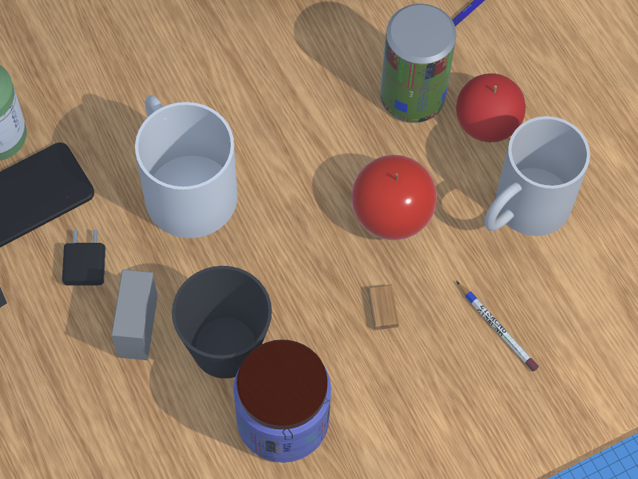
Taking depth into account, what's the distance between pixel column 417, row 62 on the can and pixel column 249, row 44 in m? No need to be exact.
Approximately 0.2 meters.

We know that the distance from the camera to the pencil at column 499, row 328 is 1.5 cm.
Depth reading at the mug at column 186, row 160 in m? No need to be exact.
Approximately 1.6 meters.

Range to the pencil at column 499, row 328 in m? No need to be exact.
1.5 cm can't be right. It looks like about 1.5 meters.

